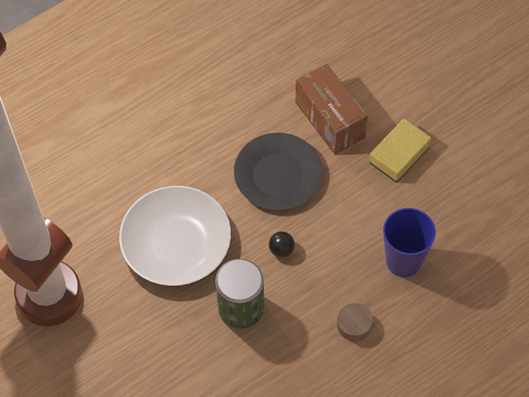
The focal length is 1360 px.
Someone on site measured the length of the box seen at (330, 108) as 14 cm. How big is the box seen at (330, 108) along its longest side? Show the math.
Real span = 14.0 cm (given)
There's nothing to calculate: the length is 14.0 cm.
